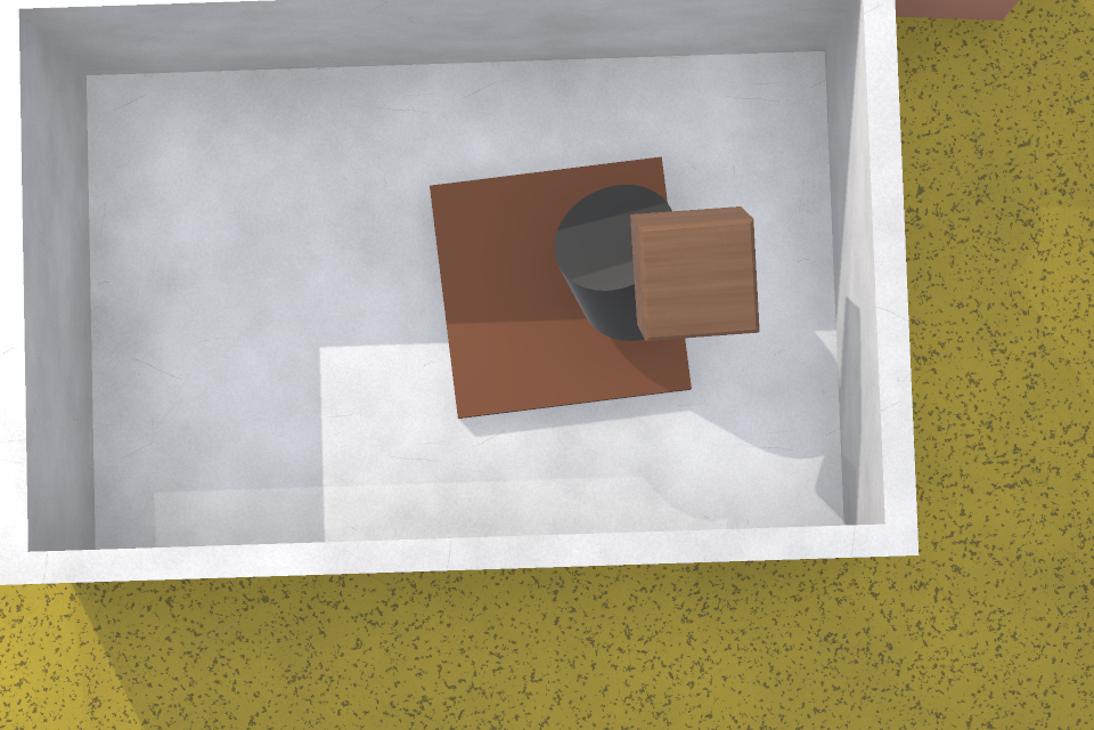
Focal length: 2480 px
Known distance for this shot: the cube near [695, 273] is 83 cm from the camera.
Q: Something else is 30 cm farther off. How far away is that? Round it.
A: 113 cm
